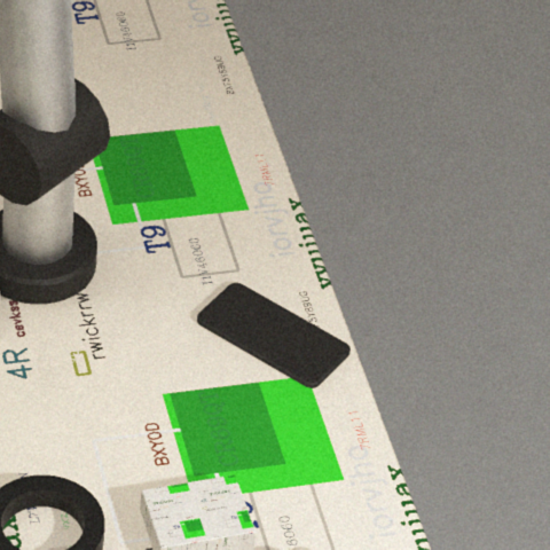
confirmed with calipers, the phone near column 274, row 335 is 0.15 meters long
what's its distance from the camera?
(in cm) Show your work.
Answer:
Real size ≈ 15.0 cm, as given
Edge pixels: (213, 300), (334, 369)
Size in pixels = √((334 - 213)² + (369 - 300)²) = 139 px
Focal length ≈ 2430 px
Depth = focal length · real size / size in pixels = 2430 · 15.0 / 139 = 262.2 cm
